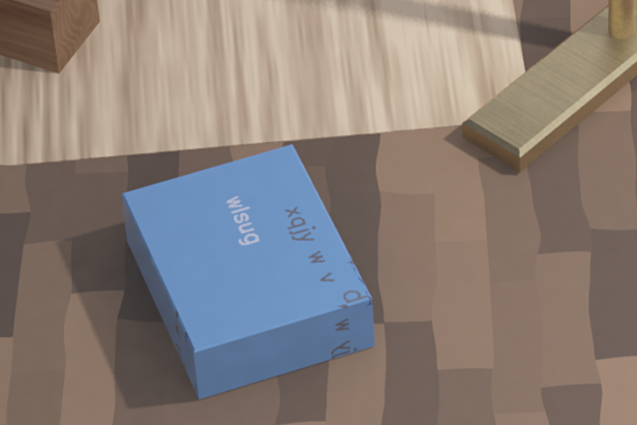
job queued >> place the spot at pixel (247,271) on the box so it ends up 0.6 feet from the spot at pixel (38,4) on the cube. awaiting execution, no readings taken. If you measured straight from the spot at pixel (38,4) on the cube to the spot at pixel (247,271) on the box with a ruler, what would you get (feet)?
0.5

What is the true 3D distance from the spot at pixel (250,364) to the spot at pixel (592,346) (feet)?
0.4

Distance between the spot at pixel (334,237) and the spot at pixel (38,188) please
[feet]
0.4

